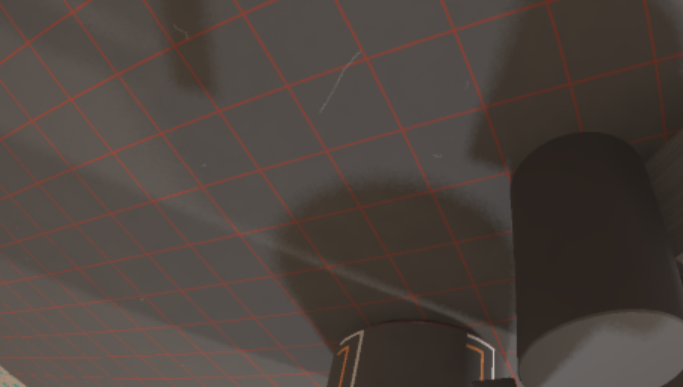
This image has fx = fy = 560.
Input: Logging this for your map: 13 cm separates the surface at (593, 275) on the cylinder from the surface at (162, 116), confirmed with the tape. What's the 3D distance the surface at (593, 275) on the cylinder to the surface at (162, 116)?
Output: It comes to 13 cm.
